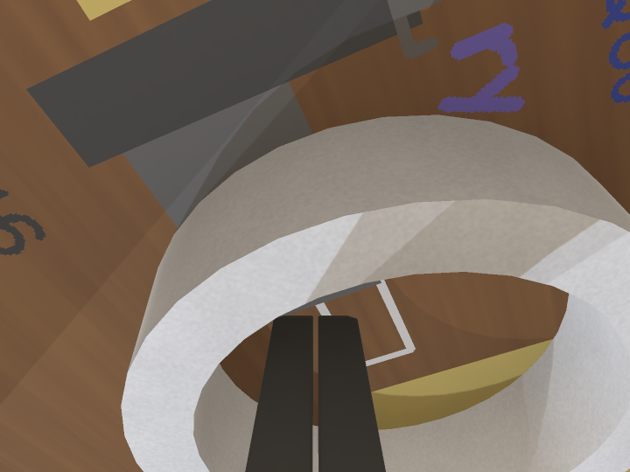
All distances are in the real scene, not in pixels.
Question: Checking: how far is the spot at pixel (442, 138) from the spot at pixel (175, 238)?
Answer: 4.7 centimetres

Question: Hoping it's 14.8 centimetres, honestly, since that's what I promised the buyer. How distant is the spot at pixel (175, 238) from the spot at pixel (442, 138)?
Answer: 4.7 centimetres

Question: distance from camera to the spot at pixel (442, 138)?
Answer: 7.3 centimetres

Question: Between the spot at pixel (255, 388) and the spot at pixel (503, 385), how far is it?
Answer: 6 centimetres

